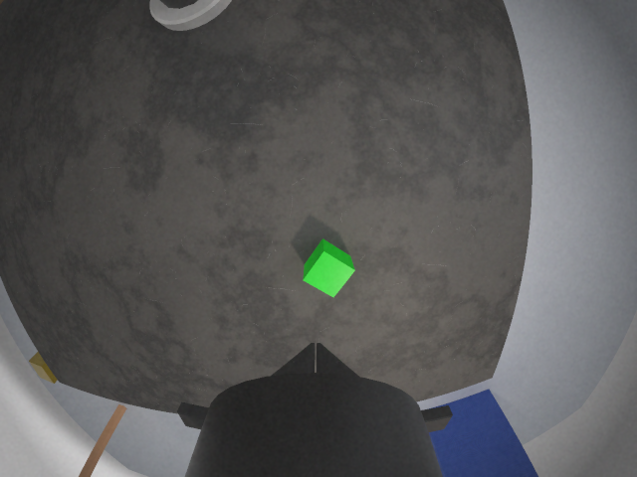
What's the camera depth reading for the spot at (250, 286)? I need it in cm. 25.9 centimetres.
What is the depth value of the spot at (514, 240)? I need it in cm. 24.8 centimetres.
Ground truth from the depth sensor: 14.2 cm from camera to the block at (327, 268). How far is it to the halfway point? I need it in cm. 7.1 centimetres.
